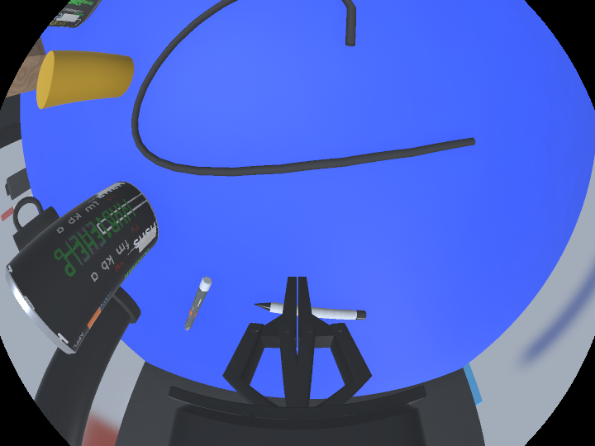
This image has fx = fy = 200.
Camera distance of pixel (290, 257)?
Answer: ~14.3 cm.
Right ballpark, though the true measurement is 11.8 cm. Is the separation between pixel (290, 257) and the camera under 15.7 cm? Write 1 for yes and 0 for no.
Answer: 1
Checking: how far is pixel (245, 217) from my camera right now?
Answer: ~10.6 cm.
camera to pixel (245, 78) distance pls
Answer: ~7 cm.
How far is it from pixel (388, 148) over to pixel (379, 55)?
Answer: ~4.6 cm.
